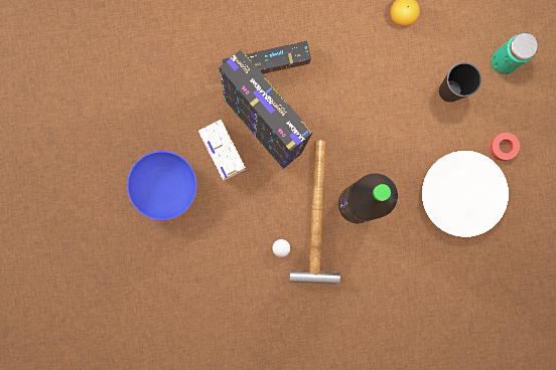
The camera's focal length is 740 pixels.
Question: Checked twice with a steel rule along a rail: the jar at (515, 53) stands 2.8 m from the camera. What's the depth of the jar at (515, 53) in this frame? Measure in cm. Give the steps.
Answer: Distance = 280.0 cm (your figure)
So the depth is 280.0 cm.
